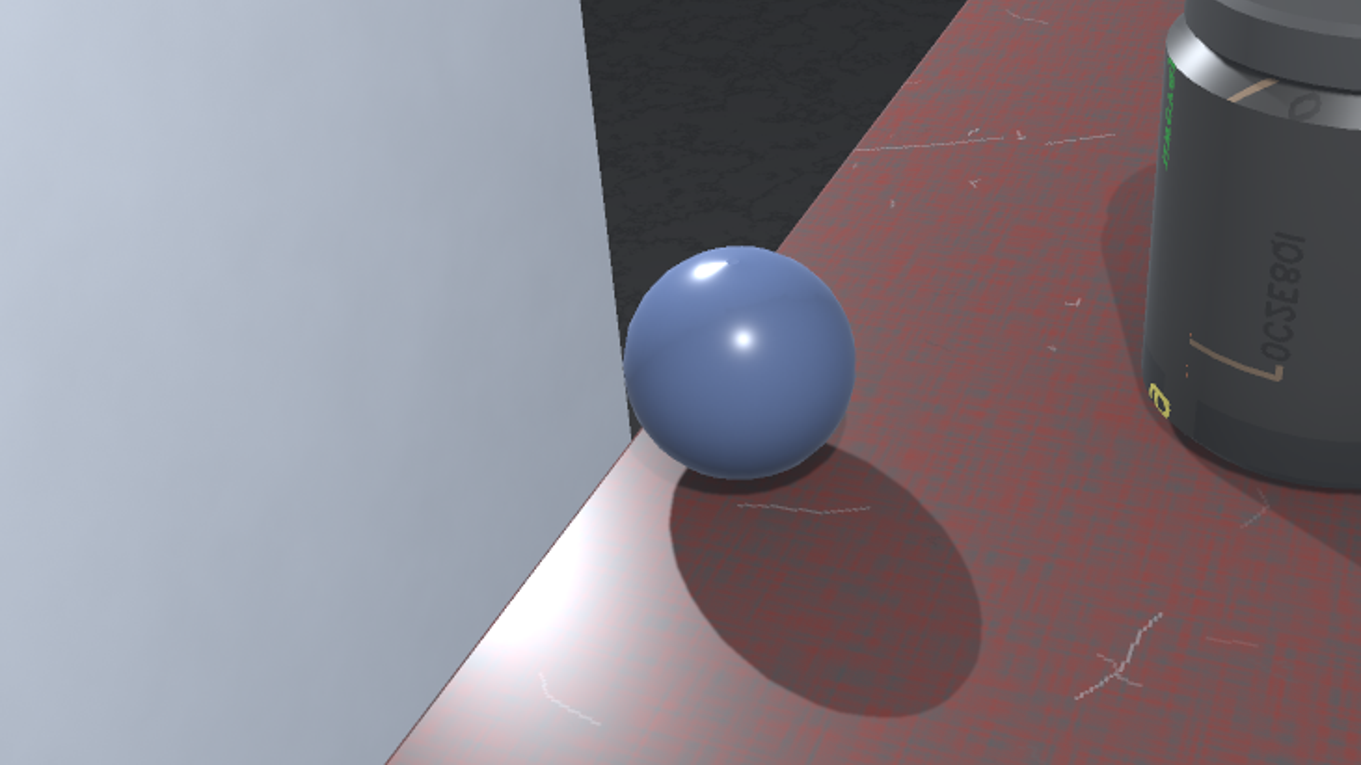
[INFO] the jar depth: 0.345m
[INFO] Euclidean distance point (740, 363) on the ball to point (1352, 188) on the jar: 0.134m
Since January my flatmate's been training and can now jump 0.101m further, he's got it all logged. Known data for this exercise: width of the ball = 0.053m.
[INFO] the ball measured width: 0.053m
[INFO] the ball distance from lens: 0.369m
